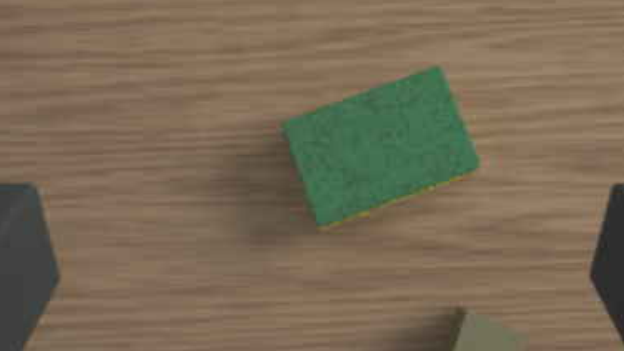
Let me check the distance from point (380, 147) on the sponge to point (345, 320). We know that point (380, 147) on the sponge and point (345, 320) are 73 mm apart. 73 mm
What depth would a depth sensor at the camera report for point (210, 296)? 277 mm
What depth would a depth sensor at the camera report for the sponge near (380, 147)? 257 mm
